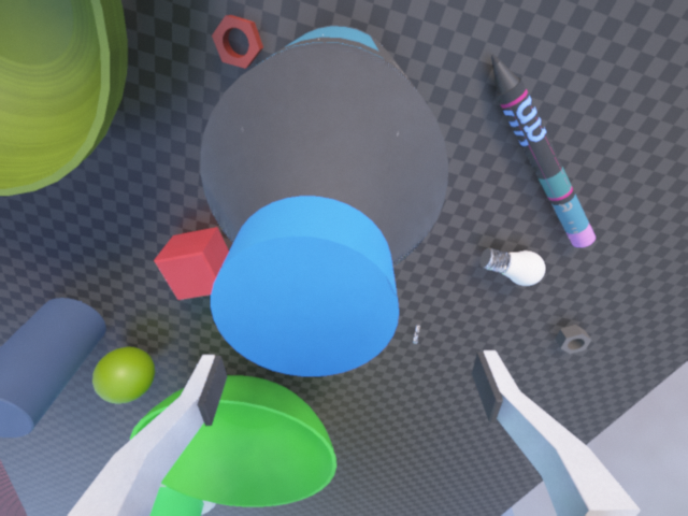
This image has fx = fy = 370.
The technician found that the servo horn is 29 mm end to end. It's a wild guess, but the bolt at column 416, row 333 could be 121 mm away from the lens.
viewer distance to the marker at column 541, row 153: 198 mm
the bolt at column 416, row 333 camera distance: 289 mm
